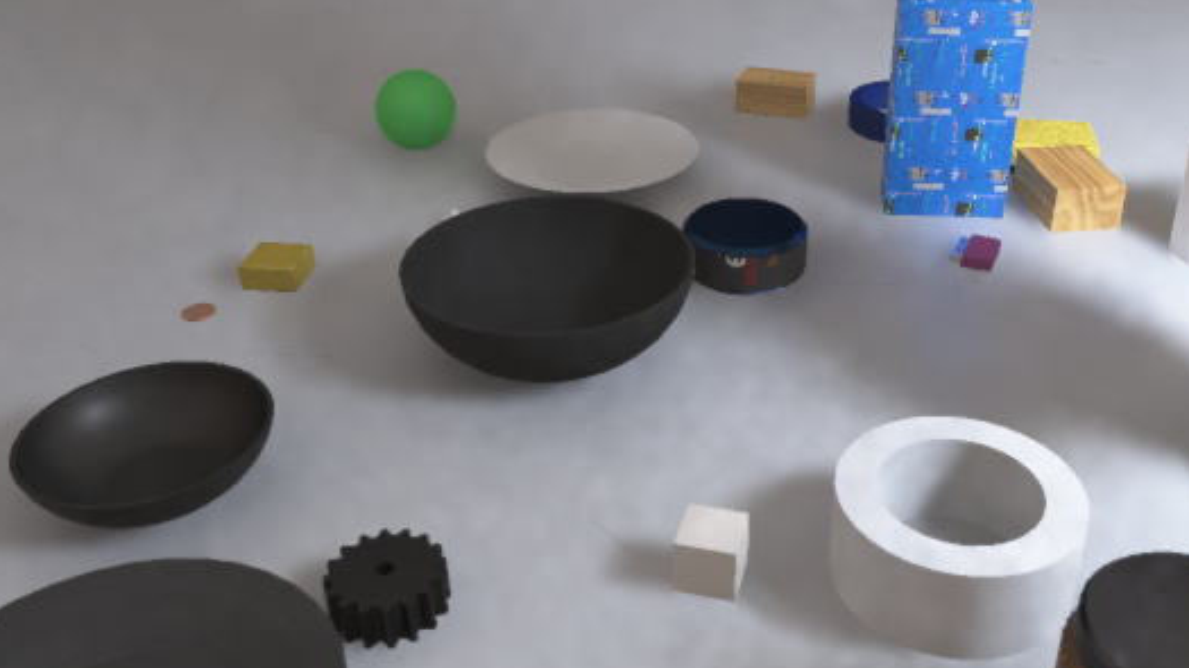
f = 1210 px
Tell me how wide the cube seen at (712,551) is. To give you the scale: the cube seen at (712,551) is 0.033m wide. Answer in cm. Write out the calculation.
Actual size ≈ 3.3 cm (your figure)
Answer: 3.3 cm
